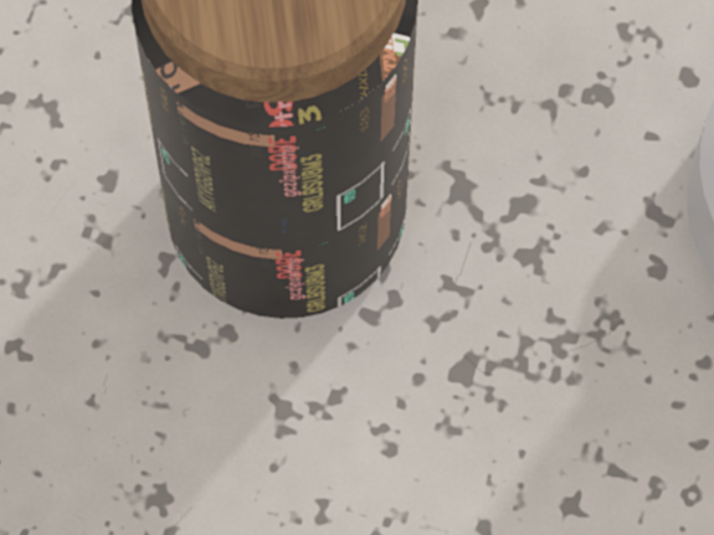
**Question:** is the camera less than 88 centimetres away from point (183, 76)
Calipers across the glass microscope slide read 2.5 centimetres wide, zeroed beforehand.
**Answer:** yes

